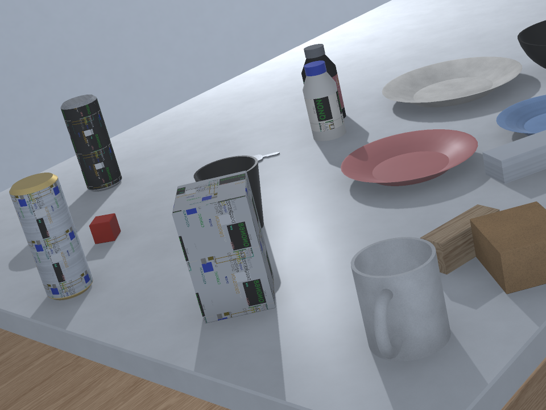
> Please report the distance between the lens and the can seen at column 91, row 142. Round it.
~127 cm
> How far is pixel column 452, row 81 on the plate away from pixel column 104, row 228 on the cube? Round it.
~60 cm
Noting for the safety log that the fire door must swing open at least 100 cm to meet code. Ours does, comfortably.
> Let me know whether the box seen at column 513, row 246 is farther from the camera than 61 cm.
yes
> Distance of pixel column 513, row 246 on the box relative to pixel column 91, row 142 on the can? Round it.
~70 cm
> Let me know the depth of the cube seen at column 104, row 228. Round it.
~111 cm
